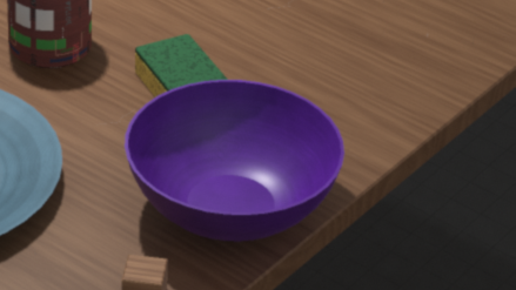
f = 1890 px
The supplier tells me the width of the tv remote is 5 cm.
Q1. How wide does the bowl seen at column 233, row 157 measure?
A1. Approximately 19 cm

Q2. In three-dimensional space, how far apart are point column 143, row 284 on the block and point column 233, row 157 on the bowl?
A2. Approximately 22 cm

